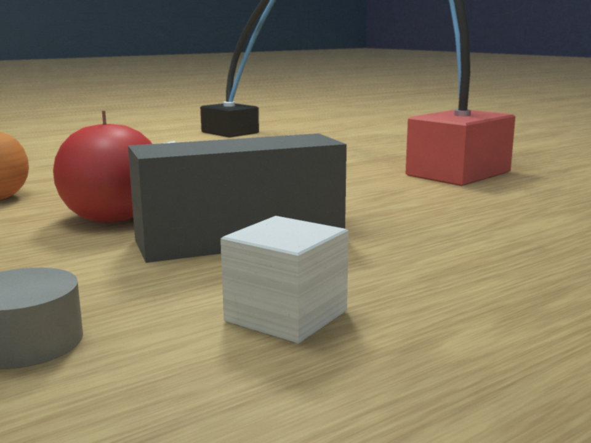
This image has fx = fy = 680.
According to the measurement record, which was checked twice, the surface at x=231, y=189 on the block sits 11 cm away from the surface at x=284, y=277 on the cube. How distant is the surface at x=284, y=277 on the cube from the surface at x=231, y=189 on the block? 11 cm.
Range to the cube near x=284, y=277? Roughly 25.4 cm.
